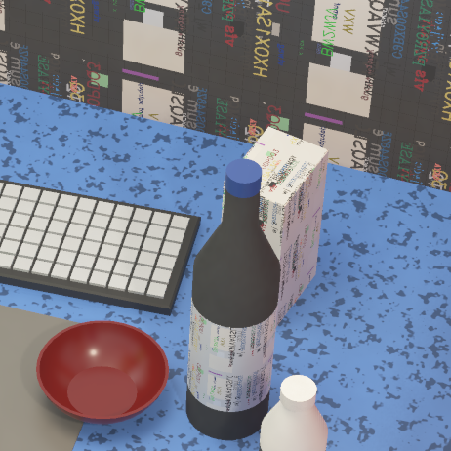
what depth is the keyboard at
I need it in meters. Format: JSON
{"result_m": 2.38}
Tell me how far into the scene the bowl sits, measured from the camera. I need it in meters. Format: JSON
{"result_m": 2.27}
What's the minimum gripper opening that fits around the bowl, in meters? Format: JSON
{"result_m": 0.12}
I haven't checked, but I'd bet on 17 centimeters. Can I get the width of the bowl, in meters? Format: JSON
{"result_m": 0.12}
